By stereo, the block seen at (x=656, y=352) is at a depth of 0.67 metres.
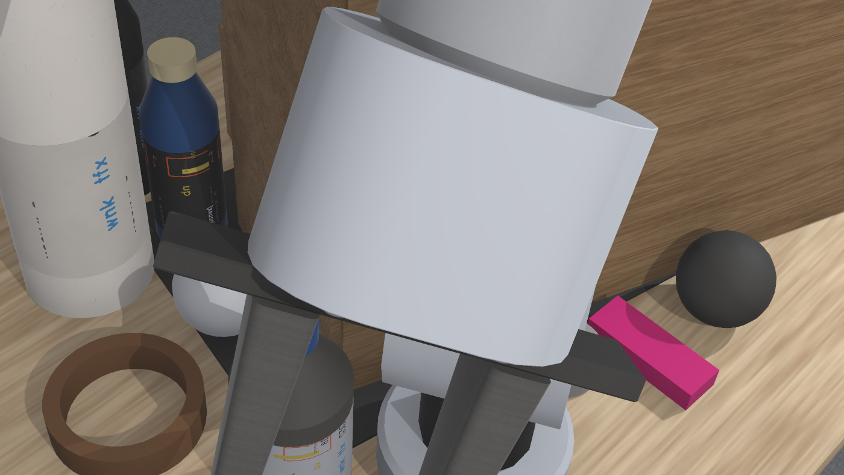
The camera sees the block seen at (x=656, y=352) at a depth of 0.67 metres.
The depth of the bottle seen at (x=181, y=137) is 0.655 metres.
